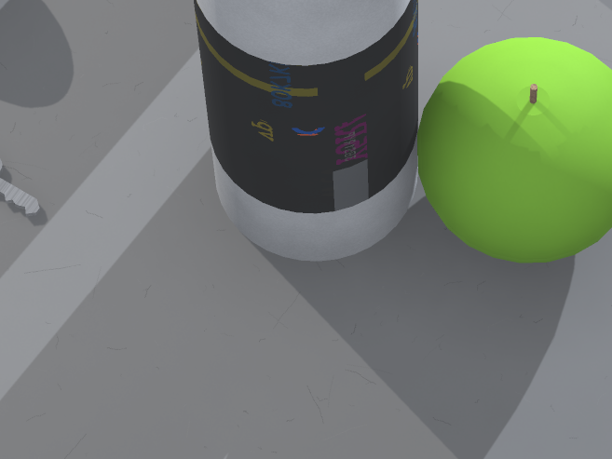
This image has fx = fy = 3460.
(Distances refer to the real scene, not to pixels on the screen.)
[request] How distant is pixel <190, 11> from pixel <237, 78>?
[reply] 0.163m.
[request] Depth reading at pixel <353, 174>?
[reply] 1.218m.
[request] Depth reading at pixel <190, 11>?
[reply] 1.323m.
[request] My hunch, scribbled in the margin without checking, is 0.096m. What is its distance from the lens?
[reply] 1.323m.
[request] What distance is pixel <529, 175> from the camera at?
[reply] 1.211m.
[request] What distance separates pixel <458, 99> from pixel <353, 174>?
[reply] 0.047m.
